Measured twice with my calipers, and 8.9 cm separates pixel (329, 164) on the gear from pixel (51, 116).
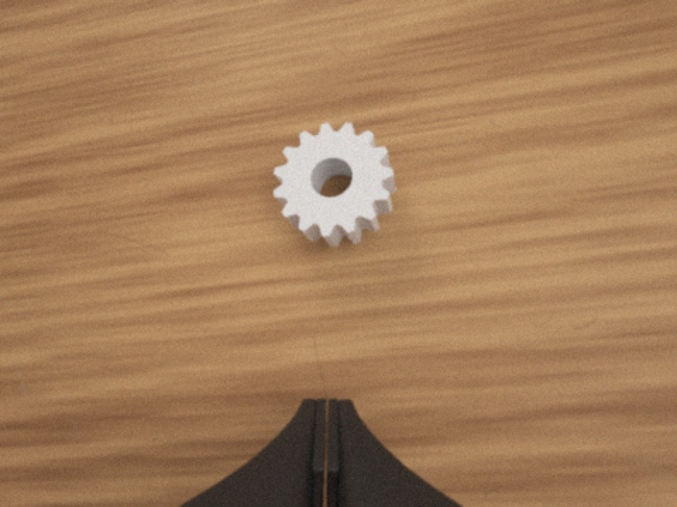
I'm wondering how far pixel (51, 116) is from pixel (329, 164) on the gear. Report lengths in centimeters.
It's 8.9 cm.
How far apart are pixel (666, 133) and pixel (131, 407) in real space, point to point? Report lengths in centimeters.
13.7 cm
